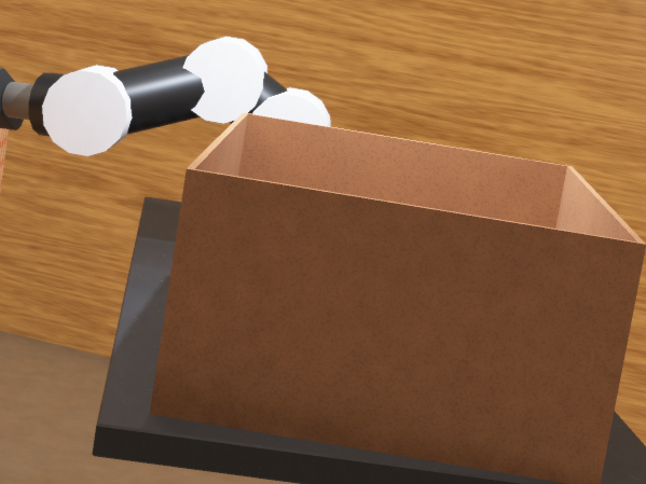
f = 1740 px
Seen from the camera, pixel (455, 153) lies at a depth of 2.1 m.
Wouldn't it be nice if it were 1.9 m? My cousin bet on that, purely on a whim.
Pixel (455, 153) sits 2.1 m from the camera.
